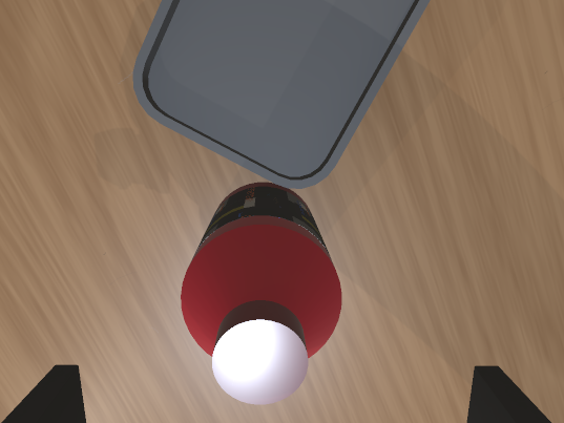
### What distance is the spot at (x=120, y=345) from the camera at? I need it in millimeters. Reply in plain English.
The distance from the camera to the spot at (x=120, y=345) is 276 millimeters.

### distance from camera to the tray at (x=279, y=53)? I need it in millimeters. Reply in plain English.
The z-distance from the camera to the tray at (x=279, y=53) is 231 millimeters.

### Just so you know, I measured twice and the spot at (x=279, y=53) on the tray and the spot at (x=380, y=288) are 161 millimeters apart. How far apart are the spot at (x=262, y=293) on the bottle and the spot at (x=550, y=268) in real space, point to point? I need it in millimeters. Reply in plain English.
A string stretched from the spot at (x=262, y=293) on the bottle to the spot at (x=550, y=268) would measure 226 millimeters.

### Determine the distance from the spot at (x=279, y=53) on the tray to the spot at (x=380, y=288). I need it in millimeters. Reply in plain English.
The direct distance between the spot at (x=279, y=53) on the tray and the spot at (x=380, y=288) works out to 161 millimeters.

